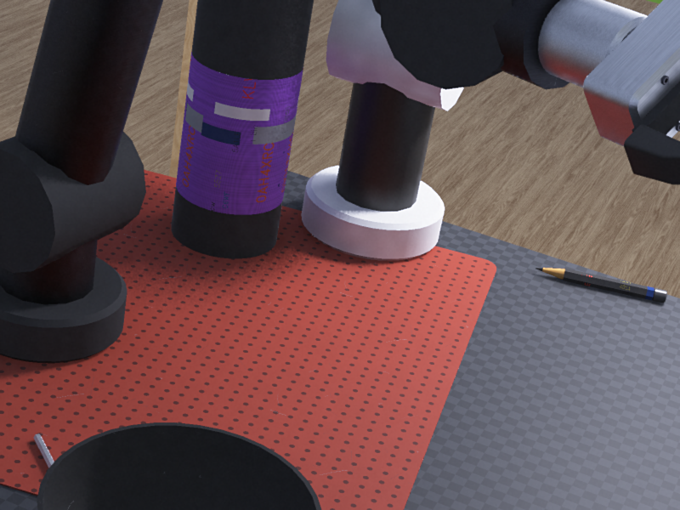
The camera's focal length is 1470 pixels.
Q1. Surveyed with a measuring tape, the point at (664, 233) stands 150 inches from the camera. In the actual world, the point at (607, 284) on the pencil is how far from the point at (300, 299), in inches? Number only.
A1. 11.1

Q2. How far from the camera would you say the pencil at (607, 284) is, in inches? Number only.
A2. 50.6

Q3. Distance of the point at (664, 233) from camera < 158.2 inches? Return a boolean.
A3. True

